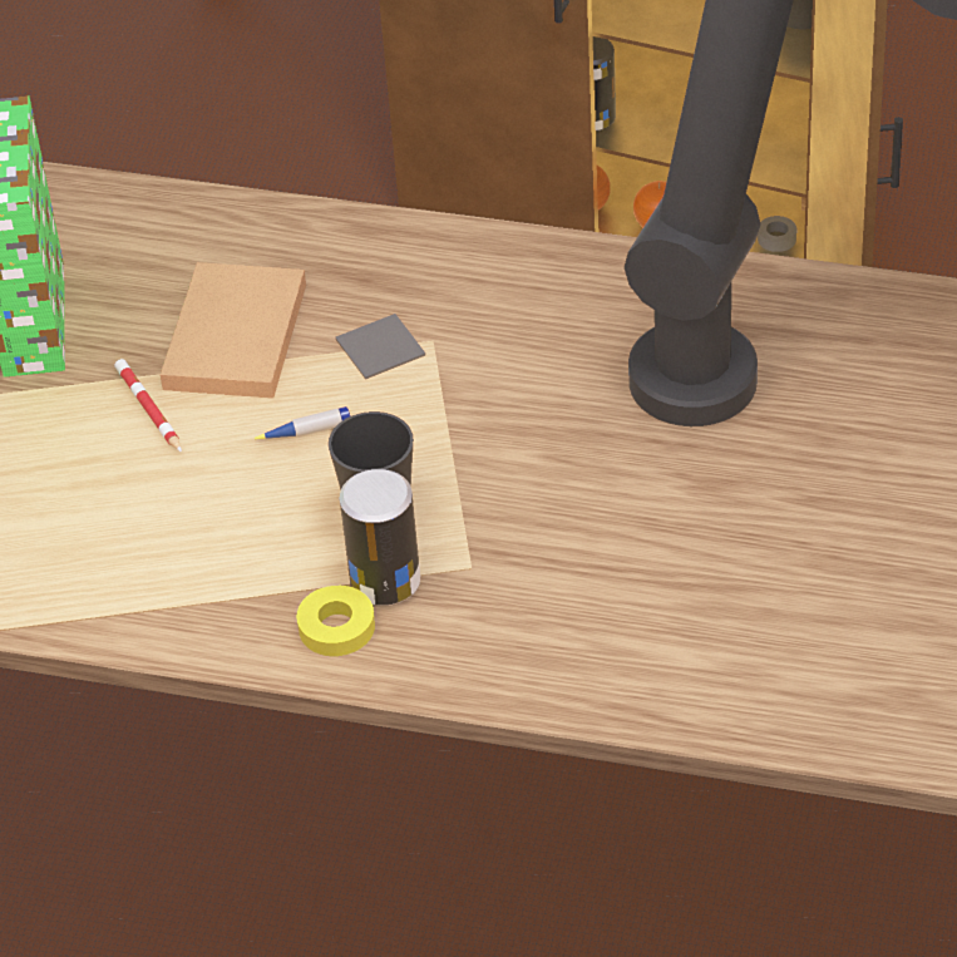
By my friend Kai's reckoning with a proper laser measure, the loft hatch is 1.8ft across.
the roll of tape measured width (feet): 0.2
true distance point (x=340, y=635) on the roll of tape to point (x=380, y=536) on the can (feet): 0.3
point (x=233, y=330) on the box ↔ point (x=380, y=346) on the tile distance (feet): 0.5
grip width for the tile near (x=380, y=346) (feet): 0.2
